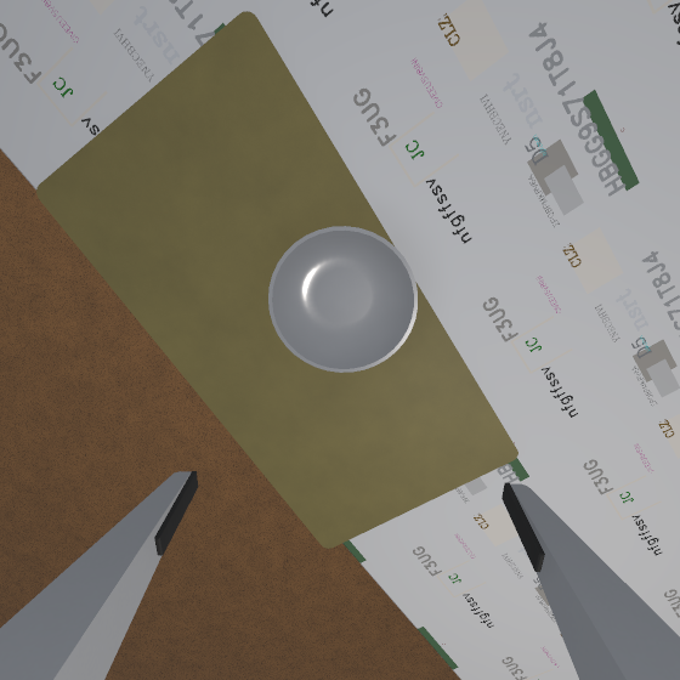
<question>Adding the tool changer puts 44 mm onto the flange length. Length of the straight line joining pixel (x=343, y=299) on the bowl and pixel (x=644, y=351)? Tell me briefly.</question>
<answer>roughly 253 mm</answer>
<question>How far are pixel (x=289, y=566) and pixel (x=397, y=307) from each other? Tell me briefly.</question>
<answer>It's about 1358 mm.</answer>
